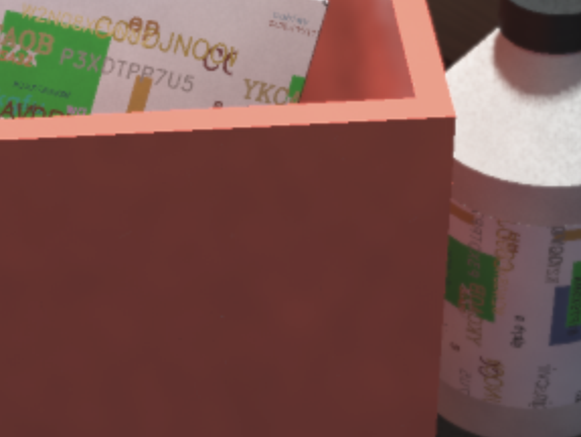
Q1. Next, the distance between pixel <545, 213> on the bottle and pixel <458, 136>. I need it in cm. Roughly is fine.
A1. 3

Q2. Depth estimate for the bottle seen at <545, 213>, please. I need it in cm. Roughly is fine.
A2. 54

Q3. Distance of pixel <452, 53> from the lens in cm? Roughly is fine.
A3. 75

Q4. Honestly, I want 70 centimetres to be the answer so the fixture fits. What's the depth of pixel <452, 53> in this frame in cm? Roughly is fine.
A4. 75

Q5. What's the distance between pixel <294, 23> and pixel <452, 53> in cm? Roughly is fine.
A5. 31

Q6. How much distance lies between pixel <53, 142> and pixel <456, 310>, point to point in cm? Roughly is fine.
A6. 25

